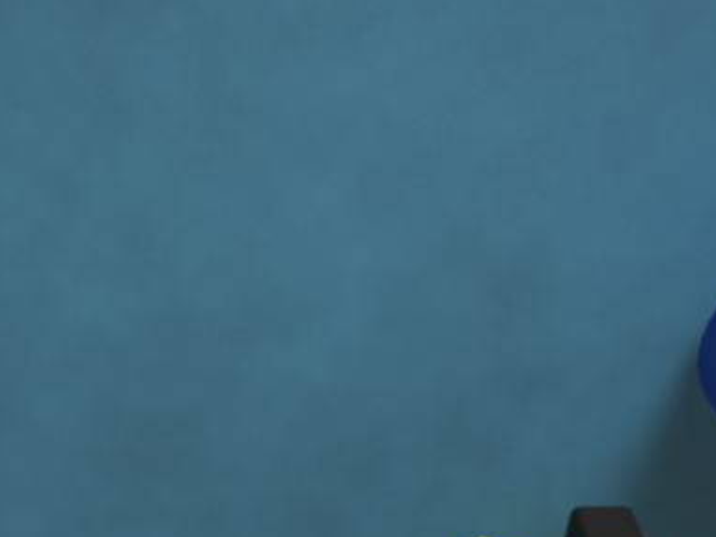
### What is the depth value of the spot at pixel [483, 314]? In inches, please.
11.2

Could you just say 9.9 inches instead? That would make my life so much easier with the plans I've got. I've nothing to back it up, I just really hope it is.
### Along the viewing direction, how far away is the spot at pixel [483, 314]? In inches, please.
11.2

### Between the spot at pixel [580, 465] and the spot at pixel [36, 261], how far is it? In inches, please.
6.2

